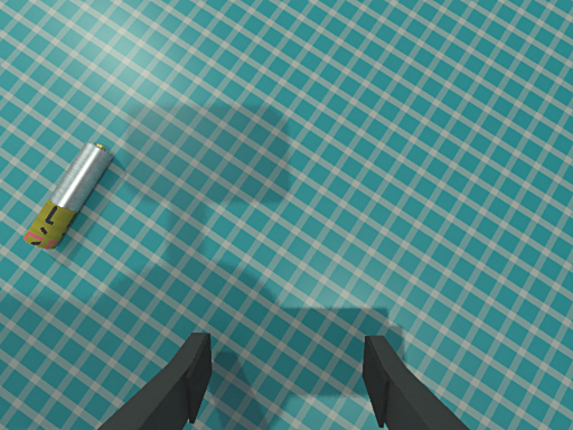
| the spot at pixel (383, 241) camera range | 11.9 centimeters. |
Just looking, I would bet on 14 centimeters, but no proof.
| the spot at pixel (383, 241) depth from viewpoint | 11.9 centimeters. |
